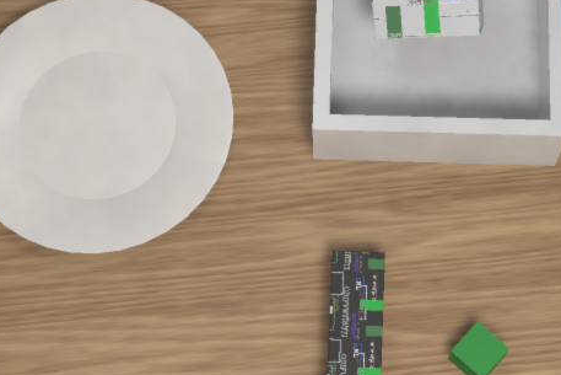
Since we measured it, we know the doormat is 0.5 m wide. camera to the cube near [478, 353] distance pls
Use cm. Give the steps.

Actual size ~ 3.3 cm
Edge pixels: (461, 338), (494, 367)
Apparent size = sqrt((494 - 461)**2 + (367 - 338)**2) = 44 px
Focal length ~ 1630 px
Depth = focal length * actual size / apparent size = 1630 * 3.3 / 44 = 122.2 cm
